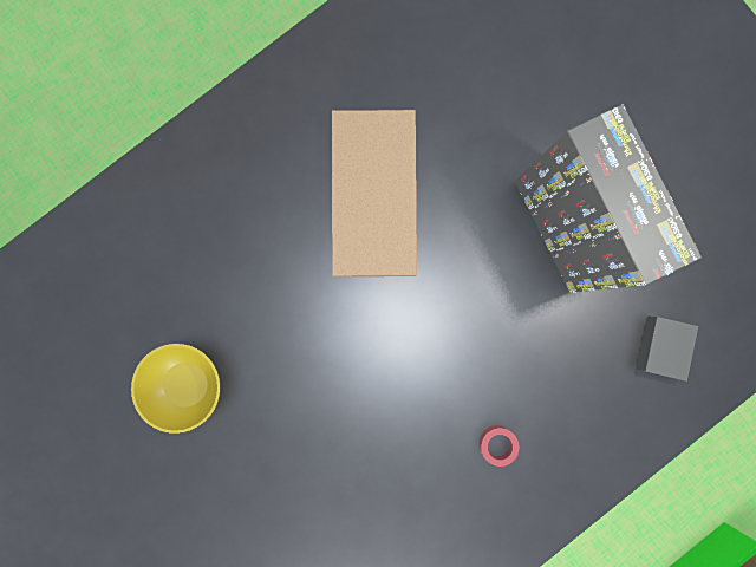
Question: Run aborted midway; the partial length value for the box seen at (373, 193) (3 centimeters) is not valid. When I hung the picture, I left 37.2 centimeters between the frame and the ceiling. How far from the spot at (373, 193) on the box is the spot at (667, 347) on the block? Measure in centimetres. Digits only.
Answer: 42

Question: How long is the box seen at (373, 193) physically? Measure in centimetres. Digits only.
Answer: 21.2

